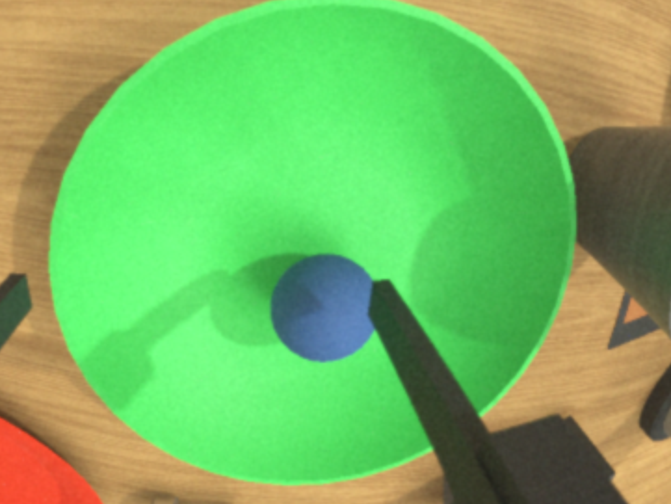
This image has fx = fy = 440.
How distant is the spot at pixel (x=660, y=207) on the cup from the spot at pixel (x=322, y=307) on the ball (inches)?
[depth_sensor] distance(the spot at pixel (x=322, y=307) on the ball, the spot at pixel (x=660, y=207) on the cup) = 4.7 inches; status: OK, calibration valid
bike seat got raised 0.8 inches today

4.7

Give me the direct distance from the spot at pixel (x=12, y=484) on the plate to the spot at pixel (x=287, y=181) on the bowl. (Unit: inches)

10.4

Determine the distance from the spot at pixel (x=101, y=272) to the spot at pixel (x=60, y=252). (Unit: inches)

0.8

